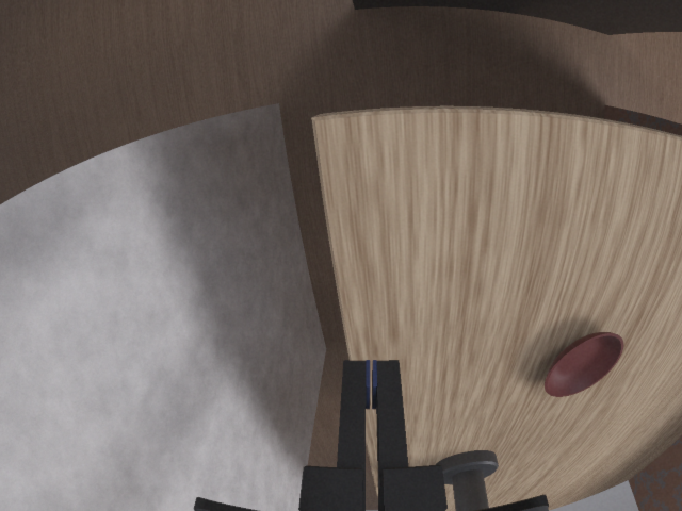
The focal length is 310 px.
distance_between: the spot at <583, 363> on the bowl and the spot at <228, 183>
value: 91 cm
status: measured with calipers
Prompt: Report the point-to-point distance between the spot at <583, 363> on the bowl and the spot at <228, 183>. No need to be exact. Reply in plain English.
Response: 91 cm

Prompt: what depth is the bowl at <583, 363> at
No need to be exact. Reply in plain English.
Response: That's 29 cm.

